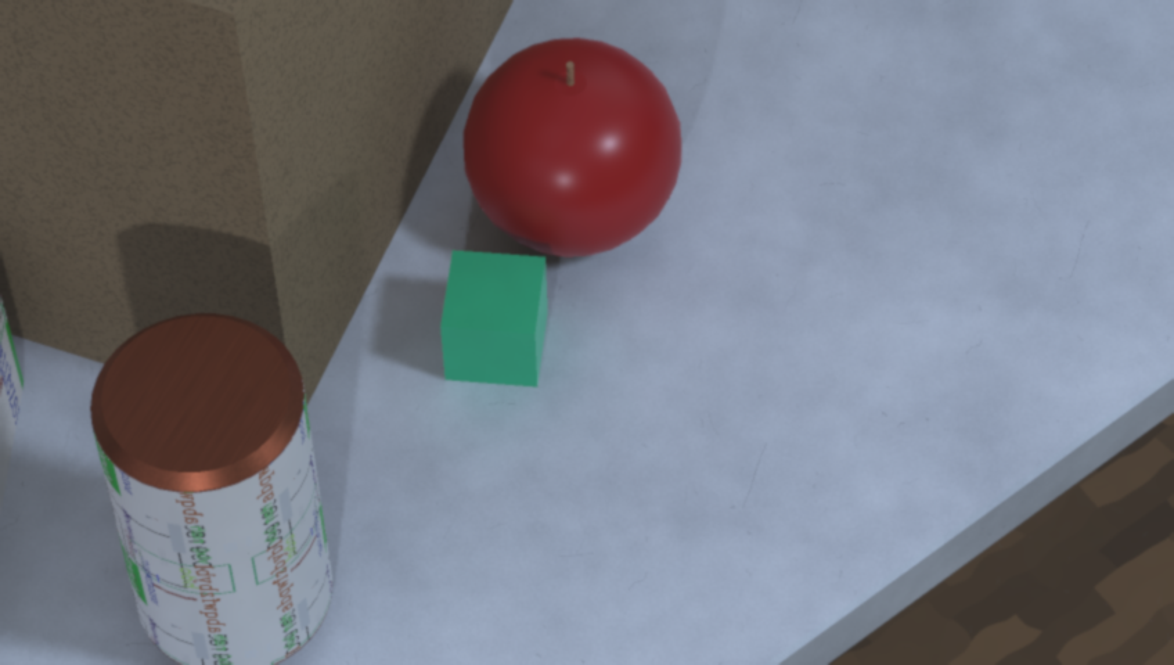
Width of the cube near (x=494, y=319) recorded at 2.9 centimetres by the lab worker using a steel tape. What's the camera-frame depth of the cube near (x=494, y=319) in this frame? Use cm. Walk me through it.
Real span = 2.9 cm (your figure)
Edge pixels: (441, 314), (546, 322)
Span in pixels = √((546 - 441)² + (322 - 314)²) = 105 px
Focal length ≈ 3360 px
Depth = focal length · real span / span in pixels = 3360 · 2.9 / 105 = 92.8 cm
